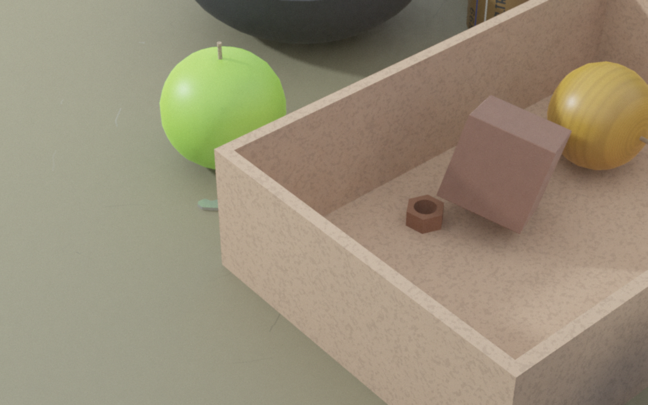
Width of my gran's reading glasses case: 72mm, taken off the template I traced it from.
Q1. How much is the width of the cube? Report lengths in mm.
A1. 50mm.

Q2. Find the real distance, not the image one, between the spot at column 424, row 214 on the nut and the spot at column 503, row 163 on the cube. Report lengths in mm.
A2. 55mm.

